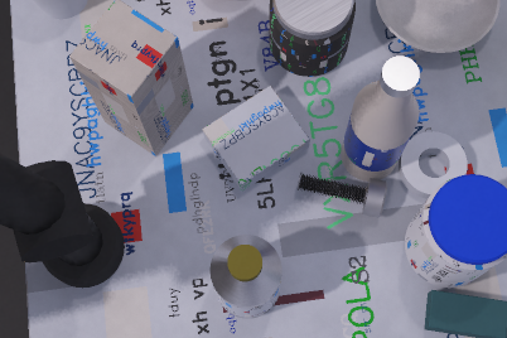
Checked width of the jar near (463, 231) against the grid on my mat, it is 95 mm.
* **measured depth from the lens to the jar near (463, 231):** 935 mm
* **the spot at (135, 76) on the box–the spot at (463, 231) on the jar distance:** 380 mm
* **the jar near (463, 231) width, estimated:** 95 mm
